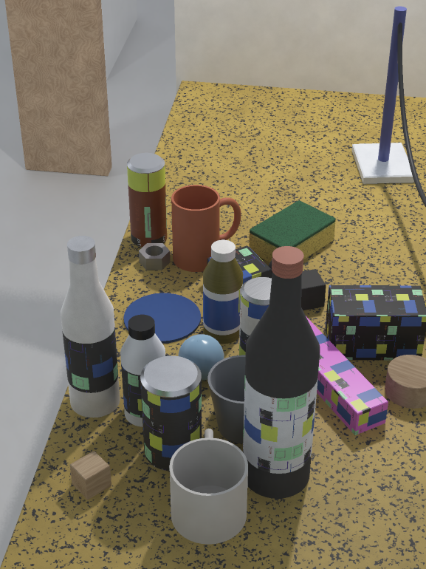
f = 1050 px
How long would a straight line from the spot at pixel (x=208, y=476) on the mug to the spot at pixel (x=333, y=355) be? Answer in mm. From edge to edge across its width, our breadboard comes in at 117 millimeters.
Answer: 239 millimeters
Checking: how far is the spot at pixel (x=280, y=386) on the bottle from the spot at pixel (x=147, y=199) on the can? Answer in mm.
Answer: 507 millimeters
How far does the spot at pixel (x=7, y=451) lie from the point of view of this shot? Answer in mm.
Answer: 2321 millimeters
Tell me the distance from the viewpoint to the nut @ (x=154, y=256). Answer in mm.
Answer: 1487 millimeters
